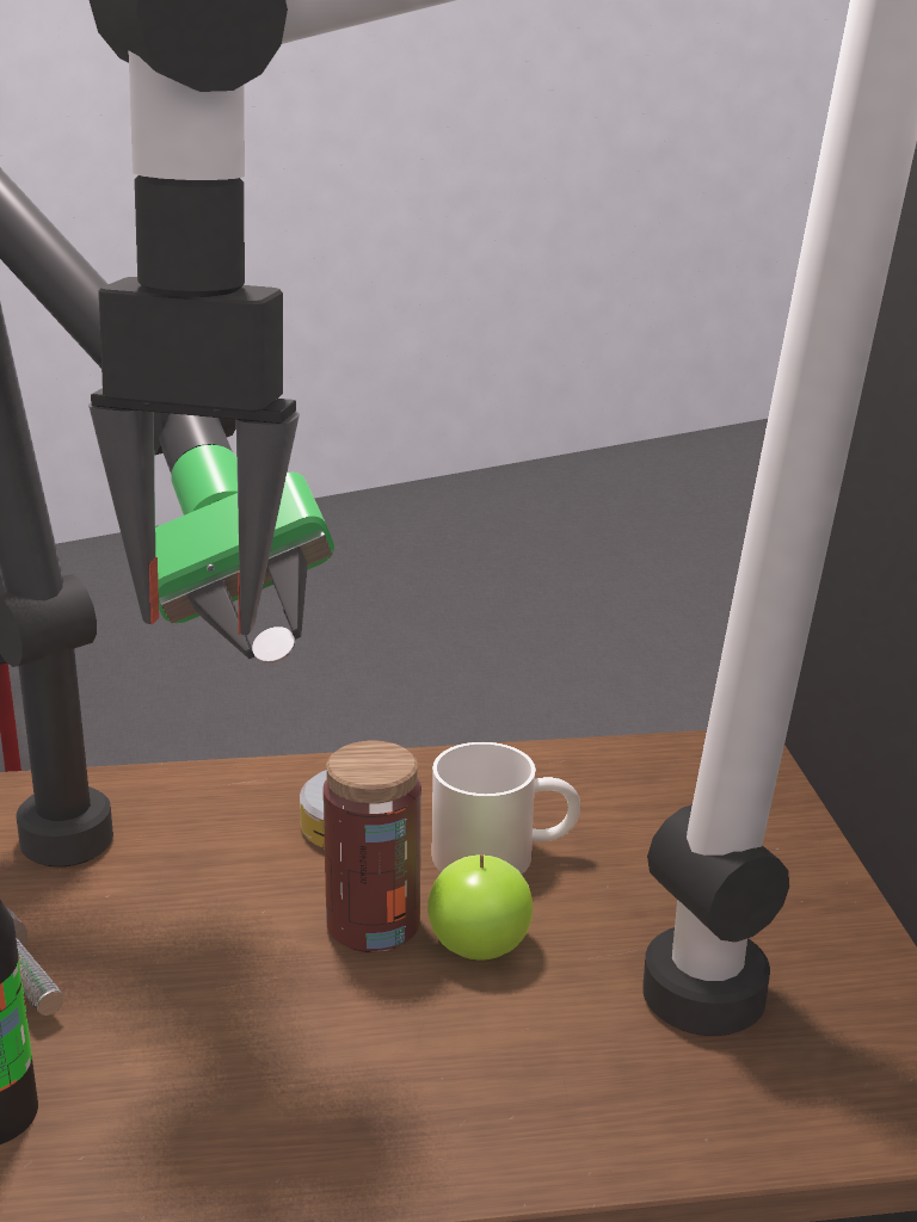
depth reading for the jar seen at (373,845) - 105.4 centimeters
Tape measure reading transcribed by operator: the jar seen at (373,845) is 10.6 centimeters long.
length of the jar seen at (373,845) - 10.6 centimeters
